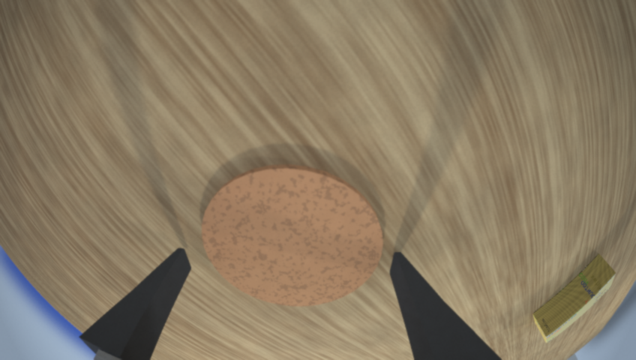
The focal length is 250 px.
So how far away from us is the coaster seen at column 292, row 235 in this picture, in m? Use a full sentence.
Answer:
The coaster seen at column 292, row 235 sits 0.111 m from the camera.
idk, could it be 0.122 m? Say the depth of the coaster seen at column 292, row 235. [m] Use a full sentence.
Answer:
The coaster seen at column 292, row 235 sits 0.111 m from the camera.
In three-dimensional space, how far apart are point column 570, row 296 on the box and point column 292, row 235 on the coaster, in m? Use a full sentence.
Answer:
The distance from point column 570, row 296 on the box to point column 292, row 235 on the coaster is 0.291 m.
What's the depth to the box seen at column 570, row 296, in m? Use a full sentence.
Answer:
The distance from the camera to the box seen at column 570, row 296 is 0.146 m.
